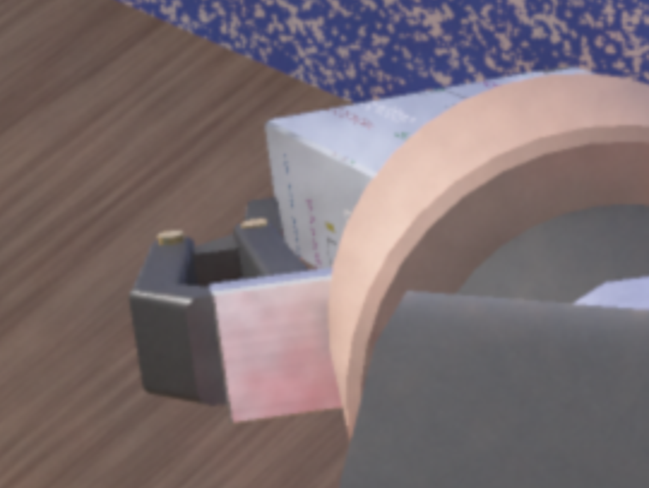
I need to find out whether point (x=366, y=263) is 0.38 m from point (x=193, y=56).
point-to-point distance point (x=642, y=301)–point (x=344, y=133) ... 0.22 m
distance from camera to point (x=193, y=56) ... 0.79 m
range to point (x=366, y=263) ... 0.4 m
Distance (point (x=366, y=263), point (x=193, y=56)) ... 0.4 m
